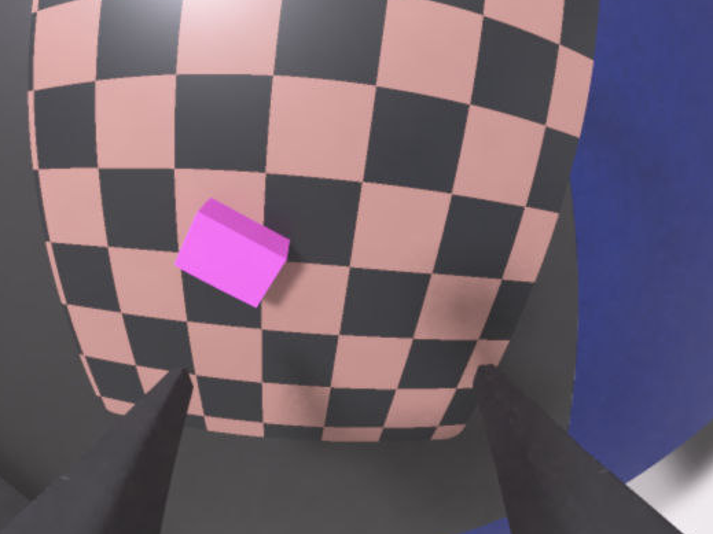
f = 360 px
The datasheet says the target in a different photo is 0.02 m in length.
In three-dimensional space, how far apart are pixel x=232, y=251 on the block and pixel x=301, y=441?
My estimate is 0.157 m.
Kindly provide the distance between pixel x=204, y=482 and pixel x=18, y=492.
Straight line: 0.465 m.
